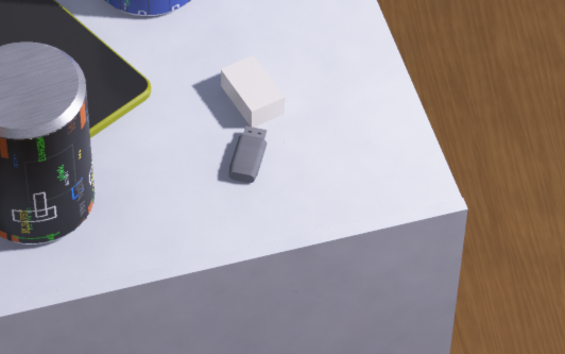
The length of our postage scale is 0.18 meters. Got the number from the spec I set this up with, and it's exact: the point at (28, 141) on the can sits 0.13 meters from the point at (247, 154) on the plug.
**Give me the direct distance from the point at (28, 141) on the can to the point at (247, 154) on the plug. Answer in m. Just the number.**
0.13

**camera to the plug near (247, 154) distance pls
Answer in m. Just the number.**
1.09

